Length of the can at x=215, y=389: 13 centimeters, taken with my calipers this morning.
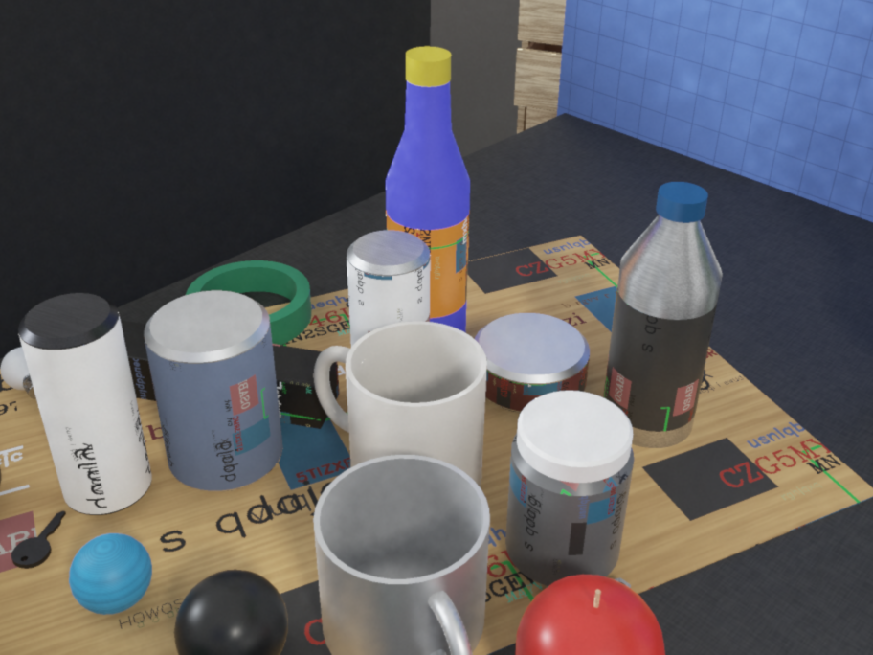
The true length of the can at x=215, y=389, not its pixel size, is 13 centimeters.
